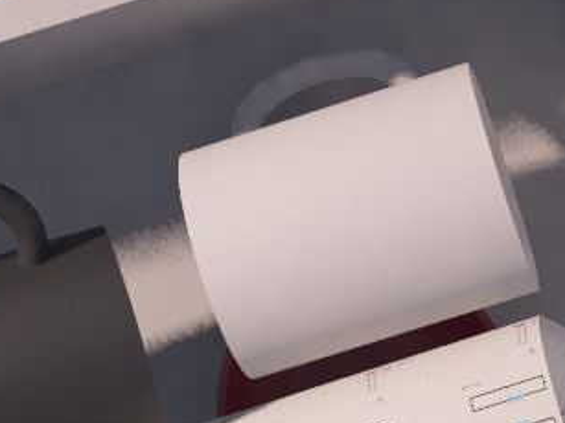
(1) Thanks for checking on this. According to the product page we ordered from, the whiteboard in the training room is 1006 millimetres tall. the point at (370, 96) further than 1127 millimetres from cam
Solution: no
